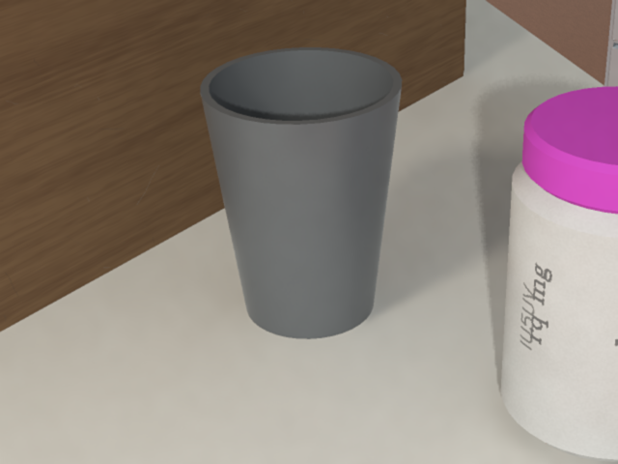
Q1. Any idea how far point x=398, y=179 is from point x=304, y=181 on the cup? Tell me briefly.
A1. The distance is about 159 millimeters.

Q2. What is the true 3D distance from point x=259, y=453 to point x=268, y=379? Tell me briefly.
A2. Looks like 40 millimeters.

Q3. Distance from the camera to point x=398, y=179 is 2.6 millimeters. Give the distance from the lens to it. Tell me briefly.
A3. 2.6 millimeters can't be right. It looks like about 553 millimeters.

